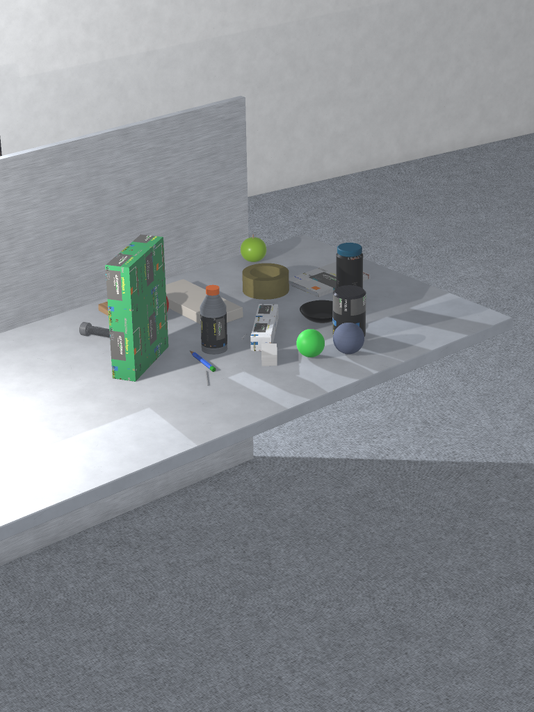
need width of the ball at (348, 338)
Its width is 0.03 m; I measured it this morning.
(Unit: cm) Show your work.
Physical size = 3.0 cm, as given
No estimate is needed, so the answer is 3.0 cm.
